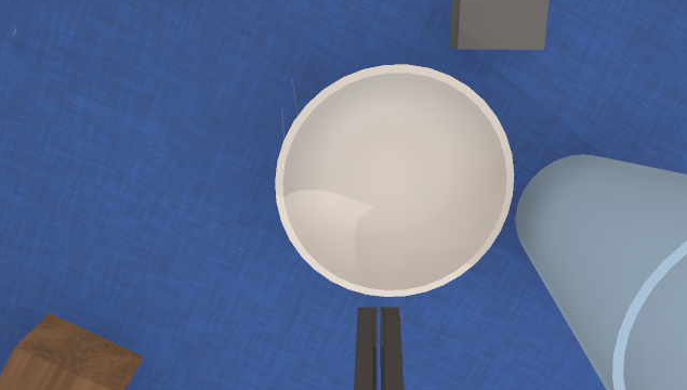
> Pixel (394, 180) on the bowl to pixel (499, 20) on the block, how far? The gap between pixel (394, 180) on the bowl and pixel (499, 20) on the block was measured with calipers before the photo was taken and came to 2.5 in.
2.5 in
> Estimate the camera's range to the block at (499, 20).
6.6 in
